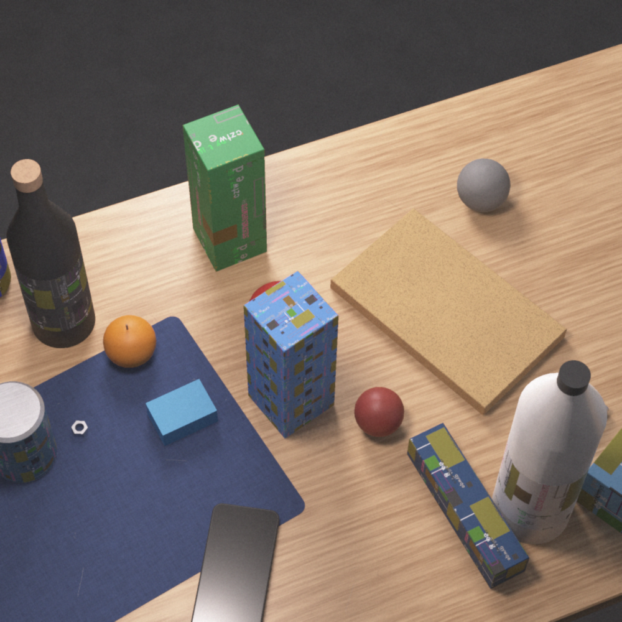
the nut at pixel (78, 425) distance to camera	1.7 m.
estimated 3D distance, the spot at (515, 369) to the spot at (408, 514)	0.2 m.
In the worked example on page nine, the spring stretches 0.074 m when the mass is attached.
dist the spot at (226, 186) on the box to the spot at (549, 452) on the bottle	0.5 m.
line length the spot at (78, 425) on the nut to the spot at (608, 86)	0.8 m.
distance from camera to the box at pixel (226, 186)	1.7 m.
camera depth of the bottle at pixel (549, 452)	1.5 m.
